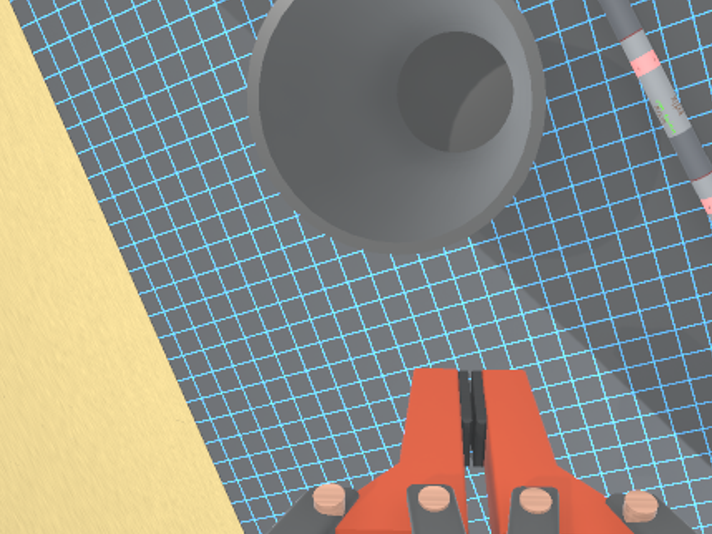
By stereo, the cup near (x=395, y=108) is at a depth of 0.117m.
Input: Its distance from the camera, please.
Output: 0.117m
